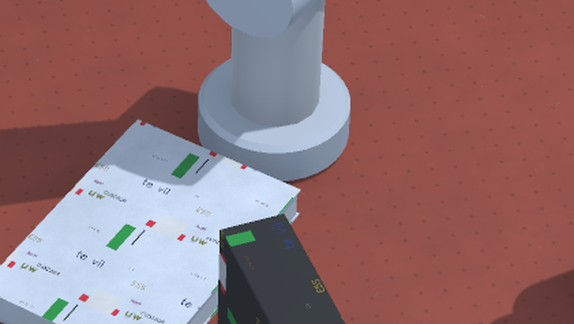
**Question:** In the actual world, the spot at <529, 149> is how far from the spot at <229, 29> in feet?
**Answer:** 0.8 feet or so.

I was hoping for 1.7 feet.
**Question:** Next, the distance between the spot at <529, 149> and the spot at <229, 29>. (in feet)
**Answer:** About 0.8 feet.

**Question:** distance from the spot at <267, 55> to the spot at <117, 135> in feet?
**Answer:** Estimated: 0.5 feet.

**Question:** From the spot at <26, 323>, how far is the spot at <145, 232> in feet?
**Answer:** About 0.3 feet apart.

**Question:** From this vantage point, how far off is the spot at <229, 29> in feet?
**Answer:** The spot at <229, 29> sits about 6.9 feet away.

